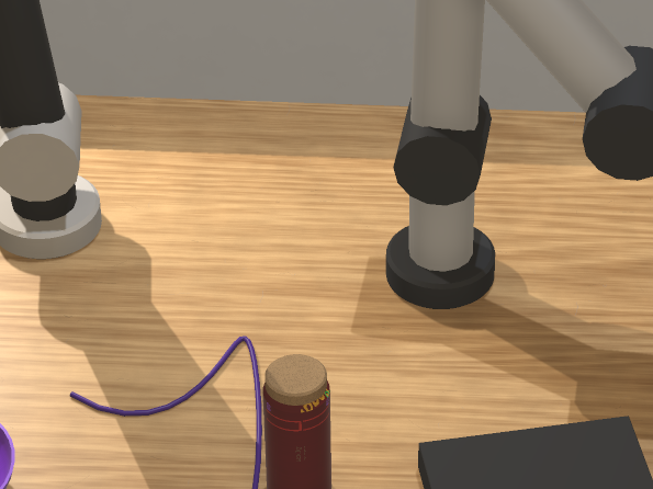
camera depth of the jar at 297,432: 2.2 m
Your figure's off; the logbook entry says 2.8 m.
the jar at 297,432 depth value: 2.8 m
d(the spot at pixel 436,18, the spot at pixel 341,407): 0.5 m
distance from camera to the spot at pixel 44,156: 3.2 m
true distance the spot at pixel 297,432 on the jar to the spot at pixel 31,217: 0.6 m
